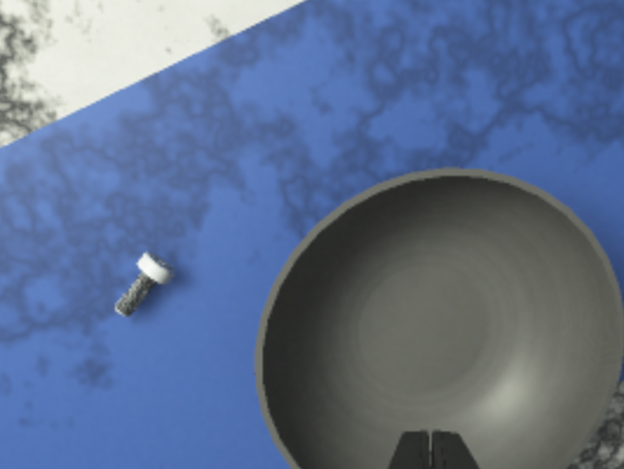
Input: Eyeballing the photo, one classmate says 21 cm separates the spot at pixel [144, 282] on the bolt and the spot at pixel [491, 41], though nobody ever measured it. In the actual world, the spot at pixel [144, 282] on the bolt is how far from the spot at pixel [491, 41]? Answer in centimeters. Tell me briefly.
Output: Close to 18.6 centimeters.
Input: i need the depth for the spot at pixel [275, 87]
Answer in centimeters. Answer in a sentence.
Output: The spot at pixel [275, 87] sits about 30.4 centimeters away.
